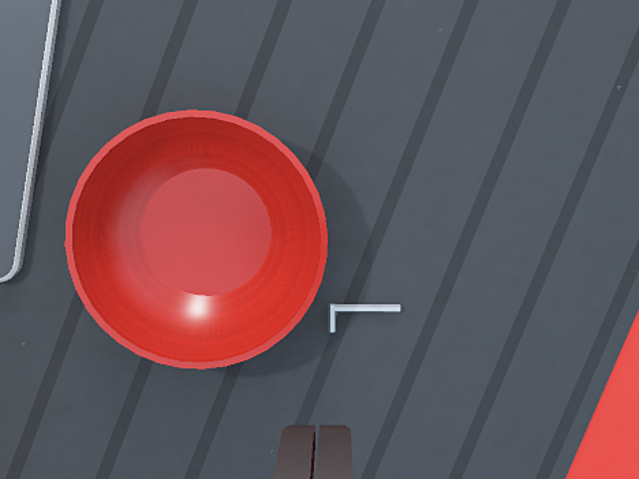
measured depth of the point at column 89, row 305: 388 mm
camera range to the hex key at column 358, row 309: 418 mm
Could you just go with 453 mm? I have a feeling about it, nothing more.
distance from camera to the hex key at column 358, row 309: 418 mm
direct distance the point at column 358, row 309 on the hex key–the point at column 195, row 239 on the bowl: 84 mm
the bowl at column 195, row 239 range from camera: 413 mm
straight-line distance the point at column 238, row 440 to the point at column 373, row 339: 83 mm
